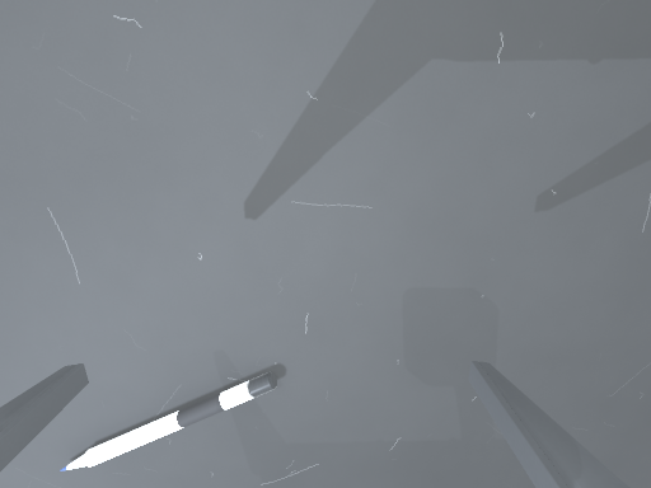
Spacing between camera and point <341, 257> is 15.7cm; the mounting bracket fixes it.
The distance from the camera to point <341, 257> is 15.7cm.
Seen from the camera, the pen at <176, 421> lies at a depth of 17.1cm.
